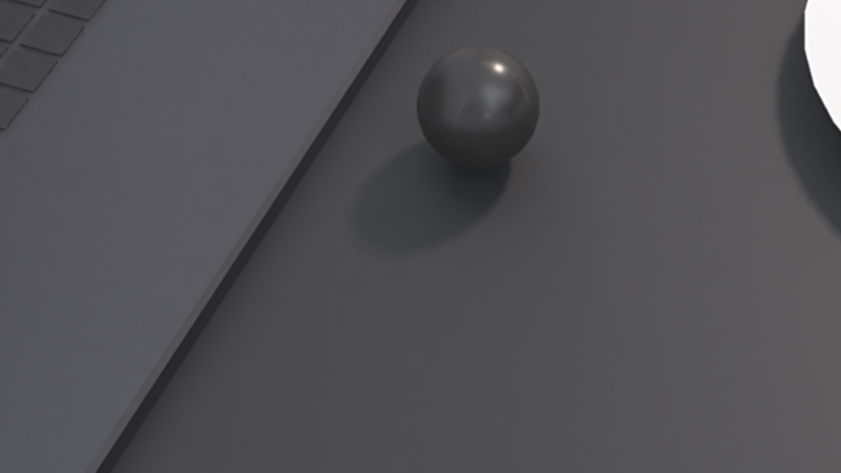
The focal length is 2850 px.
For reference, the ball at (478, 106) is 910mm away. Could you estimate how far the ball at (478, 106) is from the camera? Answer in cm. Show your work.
Depth = 91.0 cm, as given
Answer: 91.0 cm
